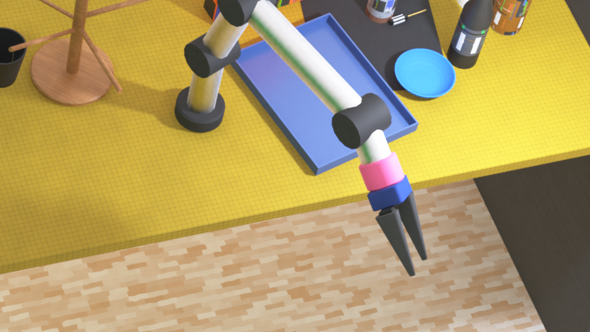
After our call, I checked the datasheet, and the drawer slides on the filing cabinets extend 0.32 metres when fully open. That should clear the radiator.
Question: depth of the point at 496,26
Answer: 4.28 metres

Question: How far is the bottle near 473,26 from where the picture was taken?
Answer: 4.12 metres

